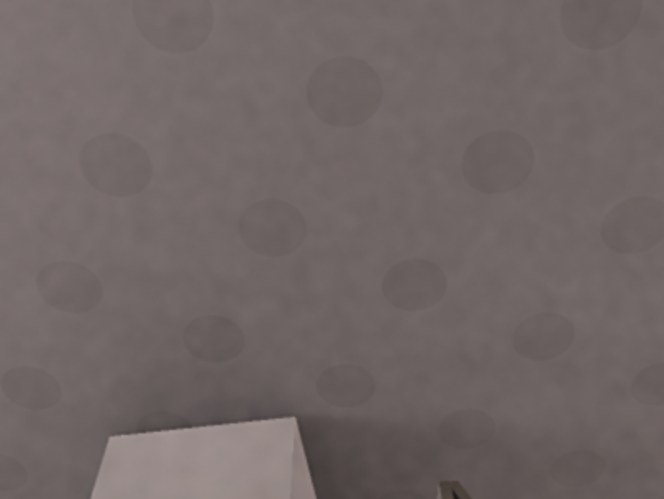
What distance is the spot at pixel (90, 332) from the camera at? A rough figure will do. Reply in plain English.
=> I'd estimate 16 cm.
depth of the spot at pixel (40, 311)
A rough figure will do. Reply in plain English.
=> Approximately 16 cm.
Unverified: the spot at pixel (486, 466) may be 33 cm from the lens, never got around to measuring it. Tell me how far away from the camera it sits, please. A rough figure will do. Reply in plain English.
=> Somewhere near 18 cm.
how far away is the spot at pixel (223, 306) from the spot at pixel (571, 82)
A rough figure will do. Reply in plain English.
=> I get 8 cm.
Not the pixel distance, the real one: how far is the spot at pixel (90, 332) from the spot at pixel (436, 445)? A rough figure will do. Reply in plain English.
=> I get 8 cm.
